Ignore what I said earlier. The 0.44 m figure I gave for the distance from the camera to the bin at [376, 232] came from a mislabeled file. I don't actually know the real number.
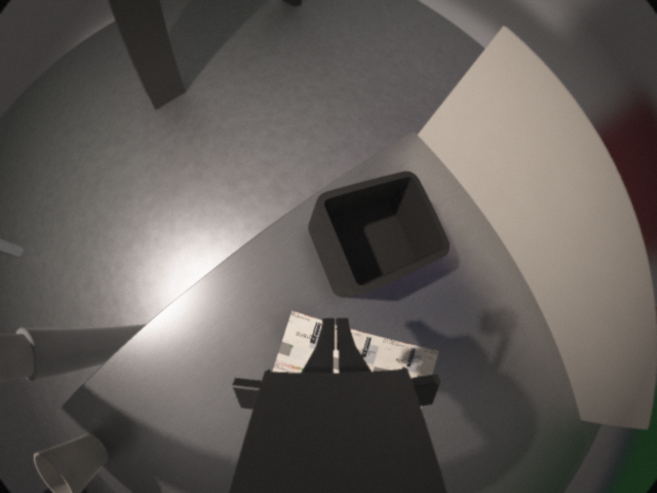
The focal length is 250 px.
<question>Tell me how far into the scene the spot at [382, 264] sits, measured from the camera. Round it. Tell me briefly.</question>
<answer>The depth is 0.32 m.</answer>
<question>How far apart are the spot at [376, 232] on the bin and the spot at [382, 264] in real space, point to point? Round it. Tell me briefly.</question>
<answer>About 0.04 m apart.</answer>
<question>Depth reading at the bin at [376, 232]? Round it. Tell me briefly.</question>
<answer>About 0.33 m.</answer>
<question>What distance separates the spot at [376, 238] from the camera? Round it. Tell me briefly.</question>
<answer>About 0.32 m.</answer>
